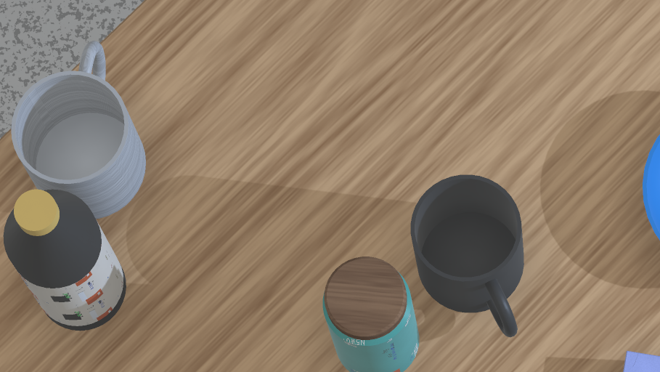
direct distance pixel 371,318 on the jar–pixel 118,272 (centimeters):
23
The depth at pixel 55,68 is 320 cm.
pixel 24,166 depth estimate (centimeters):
234
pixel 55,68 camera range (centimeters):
320
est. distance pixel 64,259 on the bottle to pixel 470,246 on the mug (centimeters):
33
